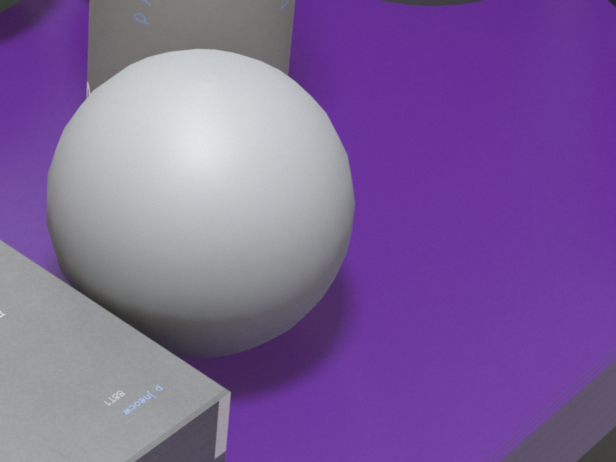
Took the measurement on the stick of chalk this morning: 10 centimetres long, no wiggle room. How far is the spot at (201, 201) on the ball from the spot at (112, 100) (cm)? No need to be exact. 3
